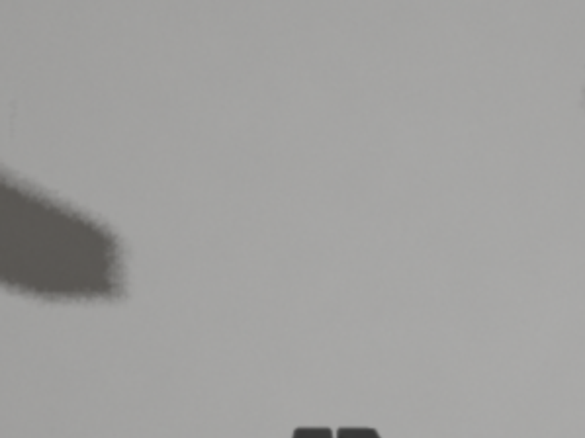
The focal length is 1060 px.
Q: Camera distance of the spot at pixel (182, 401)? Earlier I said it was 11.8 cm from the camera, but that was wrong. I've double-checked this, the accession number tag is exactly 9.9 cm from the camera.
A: 15.1 cm
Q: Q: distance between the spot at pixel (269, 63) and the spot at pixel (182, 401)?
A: 5.1 cm
